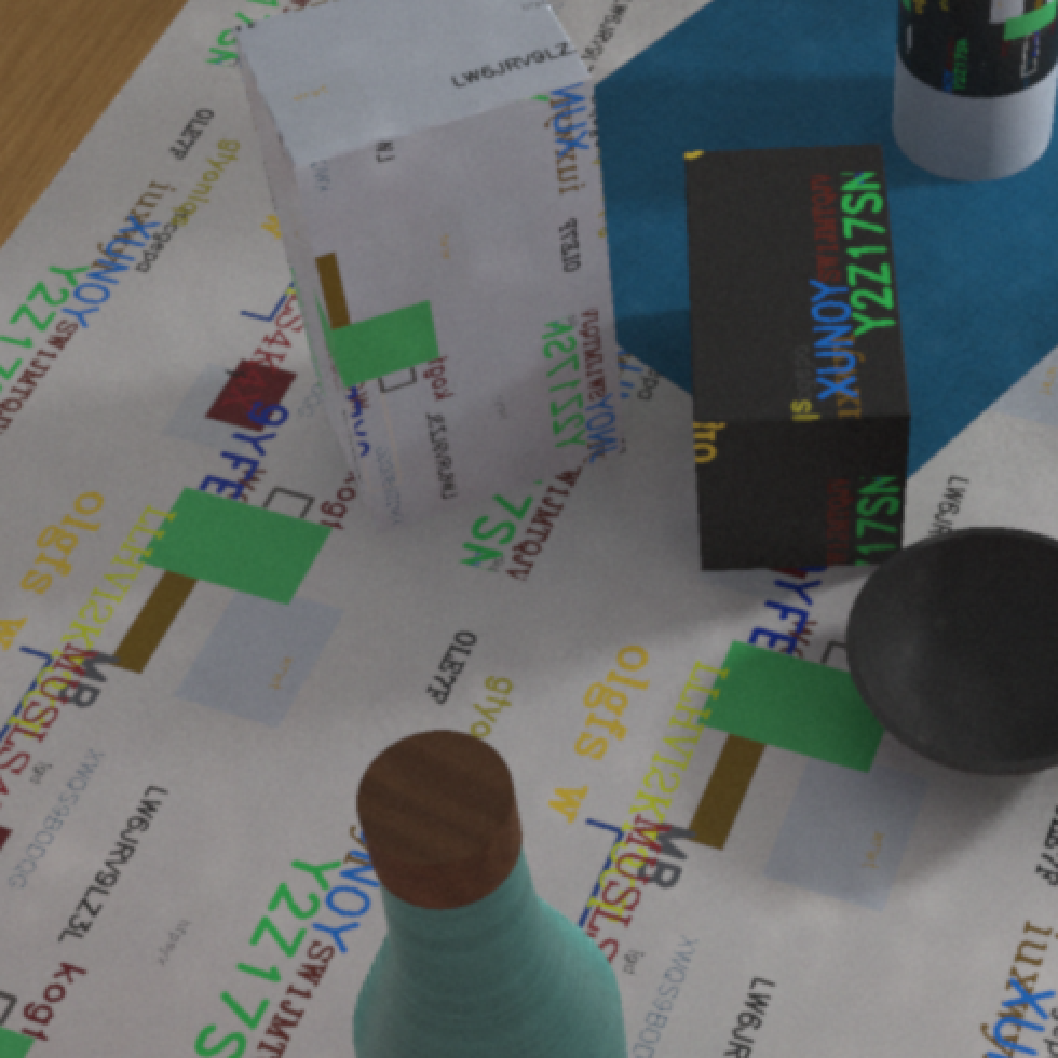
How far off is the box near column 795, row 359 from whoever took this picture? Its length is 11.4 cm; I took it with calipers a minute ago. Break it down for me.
Physical size ≈ 11.4 cm (given)
Edges: (791, 146), (807, 567)
Size in pixels = √((807 − 791)² + (567 − 146)²) = 421 px
Focal length ≈ 2300 px
Distance from the camera = focal length × physical size ÷ size in pixels = 2300 × 11.4 ÷ 421 = 62.3 cm
